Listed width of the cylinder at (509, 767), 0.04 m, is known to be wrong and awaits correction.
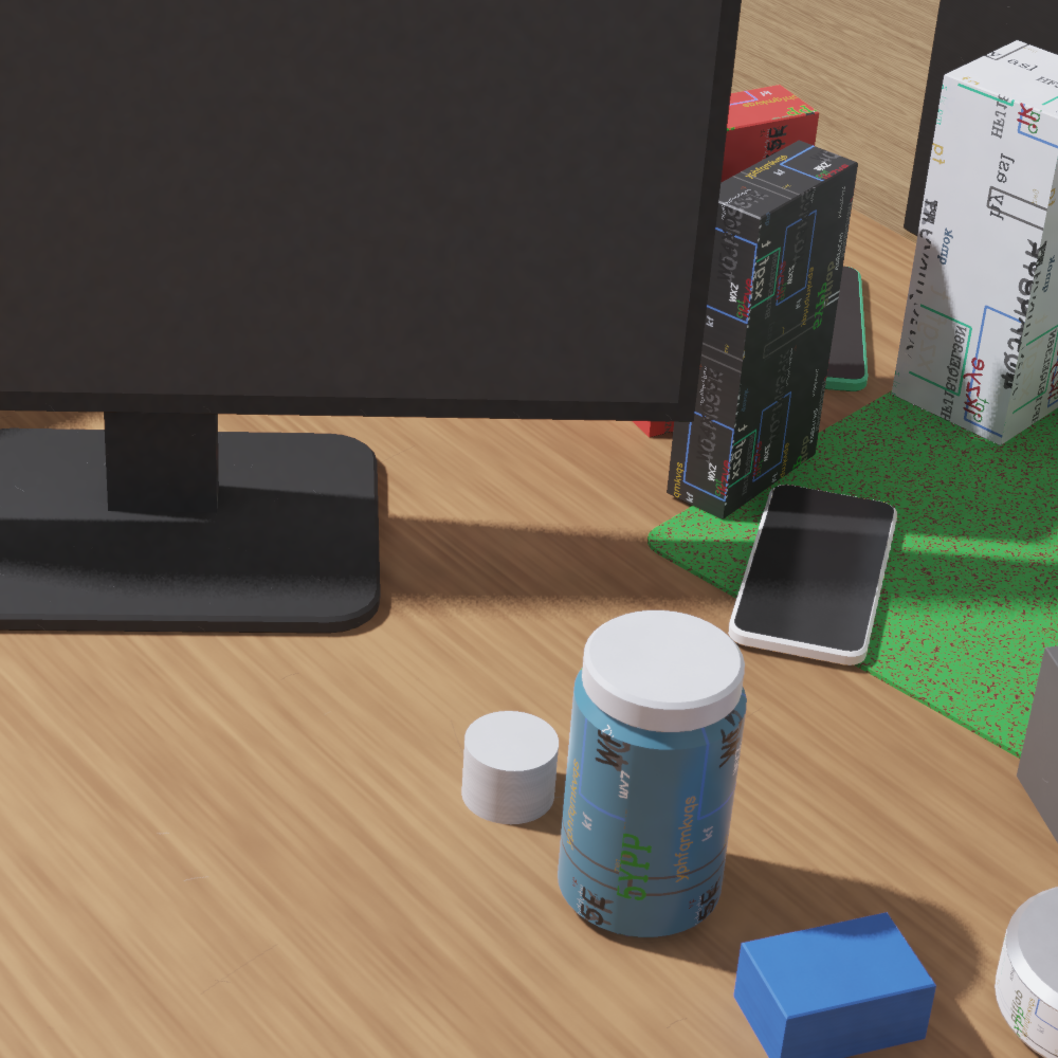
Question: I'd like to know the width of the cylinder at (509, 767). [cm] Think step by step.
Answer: Distance ≈ 108.5 cm
Edges: (464, 764), (556, 770)
Apparent span = √((556 − 464)² + (770 − 764)²) = 92 px
Focal length ≈ 2470 px
Physical span = distance × apparent span / focal length = 108.5 × 92 / 2470 = 4.0 cm
